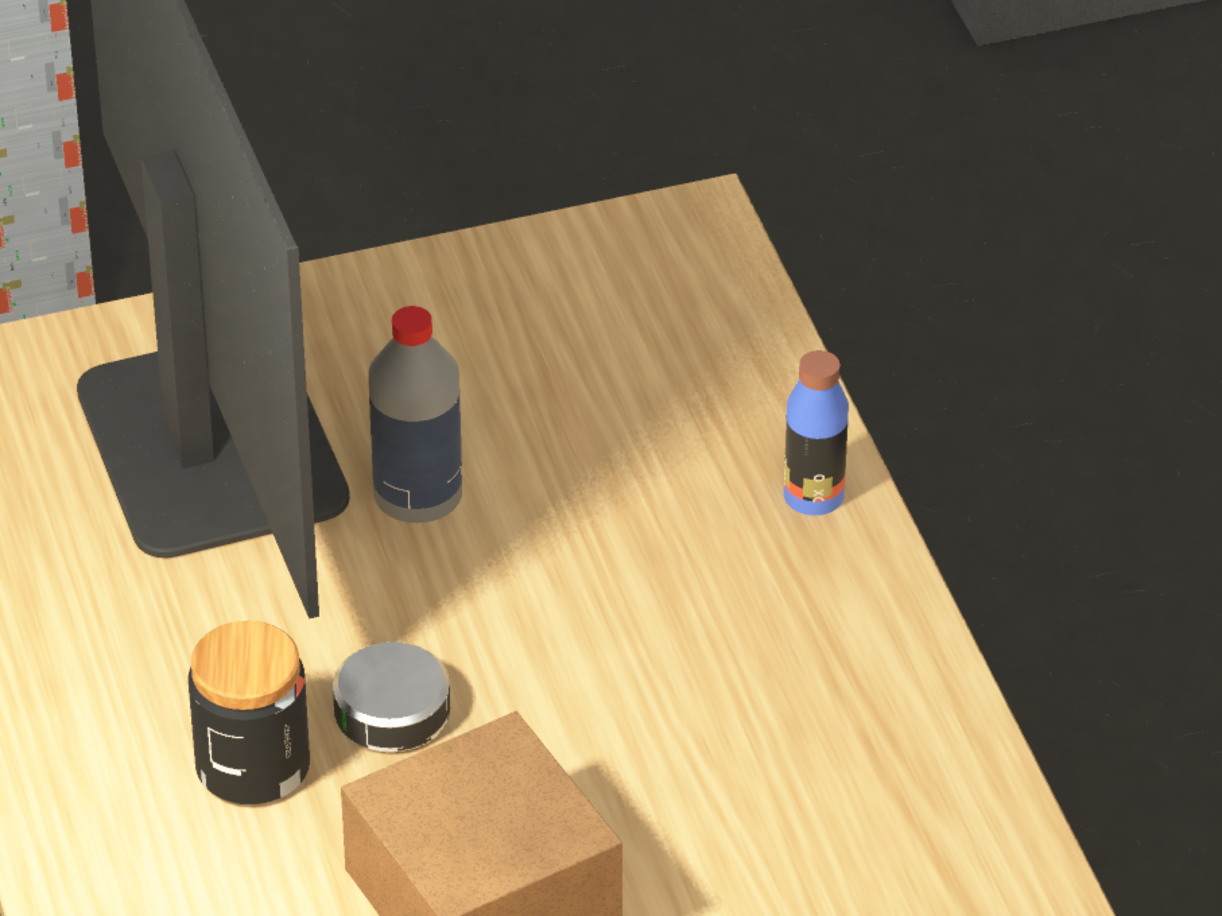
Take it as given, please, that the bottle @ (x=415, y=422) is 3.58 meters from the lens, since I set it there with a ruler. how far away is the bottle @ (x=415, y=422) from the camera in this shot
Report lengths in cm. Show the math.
Depth = 358.0 cm (your figure)
Answer: 358.0 cm
